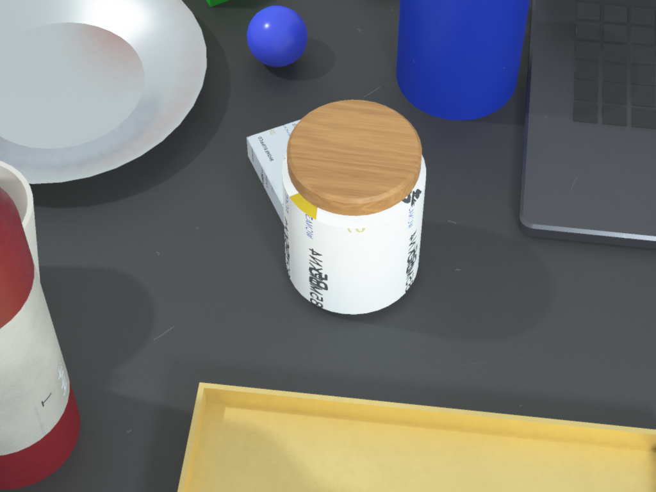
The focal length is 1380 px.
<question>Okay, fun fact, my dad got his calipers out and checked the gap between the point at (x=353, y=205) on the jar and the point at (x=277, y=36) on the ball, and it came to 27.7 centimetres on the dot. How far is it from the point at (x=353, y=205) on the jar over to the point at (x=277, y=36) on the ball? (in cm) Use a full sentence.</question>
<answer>The distance from the point at (x=353, y=205) on the jar to the point at (x=277, y=36) on the ball is 27.7 centimetres.</answer>
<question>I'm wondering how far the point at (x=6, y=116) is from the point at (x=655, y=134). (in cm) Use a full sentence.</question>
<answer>From the point at (x=655, y=134) to the point at (x=6, y=116) it is 54.8 centimetres.</answer>
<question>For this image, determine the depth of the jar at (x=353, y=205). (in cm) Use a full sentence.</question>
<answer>The distance between the lens and the jar at (x=353, y=205) is 95.1 centimetres.</answer>
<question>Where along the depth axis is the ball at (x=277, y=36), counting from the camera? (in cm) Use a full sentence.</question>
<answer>The camera is separated from the ball at (x=277, y=36) by 117.5 centimetres.</answer>
